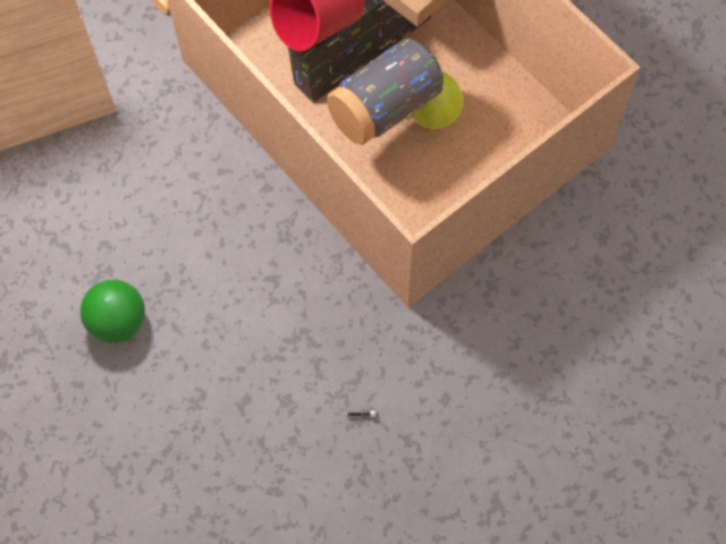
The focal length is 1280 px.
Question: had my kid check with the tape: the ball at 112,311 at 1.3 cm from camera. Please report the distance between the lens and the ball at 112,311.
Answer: About 1.3 metres, going by the photo. Is 1.3 cm a typo?

